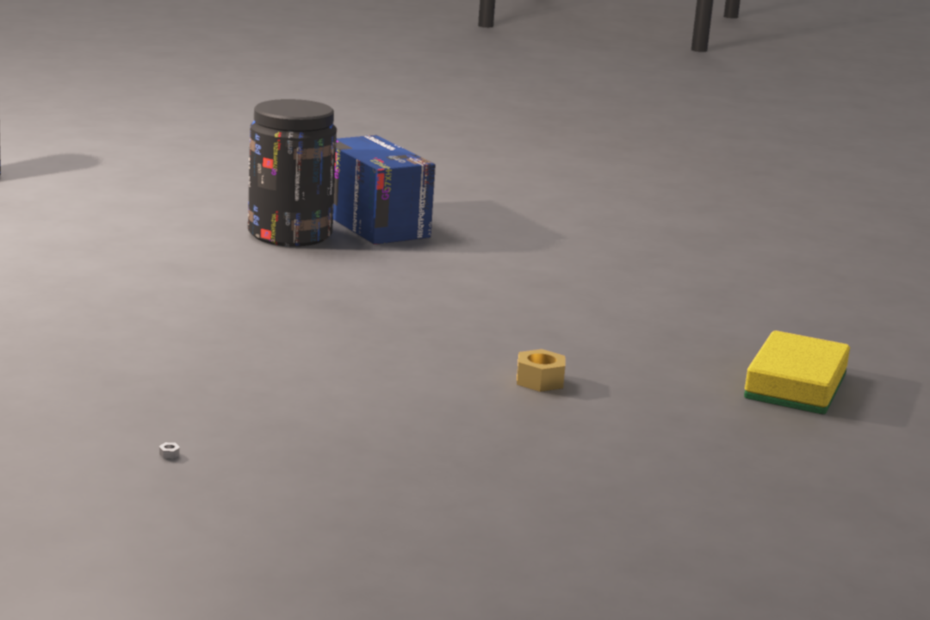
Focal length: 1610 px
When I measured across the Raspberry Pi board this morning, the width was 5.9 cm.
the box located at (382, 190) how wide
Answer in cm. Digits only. 11
